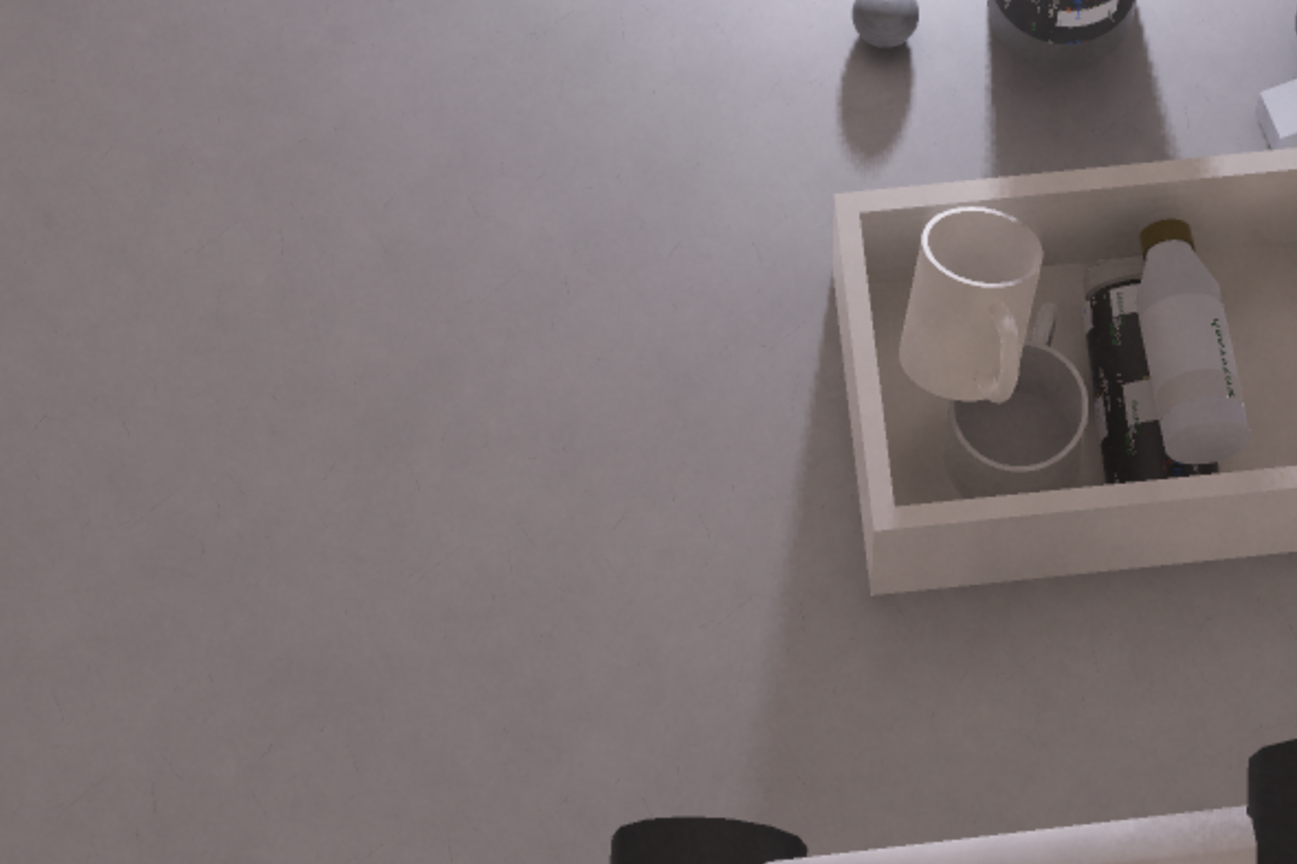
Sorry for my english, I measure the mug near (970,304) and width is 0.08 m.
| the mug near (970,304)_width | 0.08 m |
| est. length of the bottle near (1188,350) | 0.17 m |
